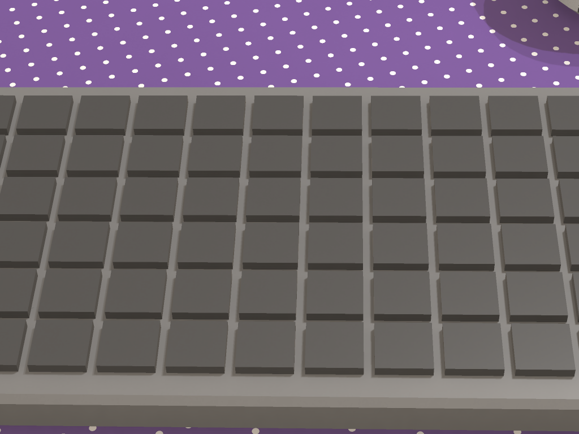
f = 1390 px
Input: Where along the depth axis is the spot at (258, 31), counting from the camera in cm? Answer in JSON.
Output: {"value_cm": 50.5}
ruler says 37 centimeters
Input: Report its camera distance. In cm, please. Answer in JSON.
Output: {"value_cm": 37}
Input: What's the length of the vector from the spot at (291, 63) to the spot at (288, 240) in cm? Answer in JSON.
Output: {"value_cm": 7.5}
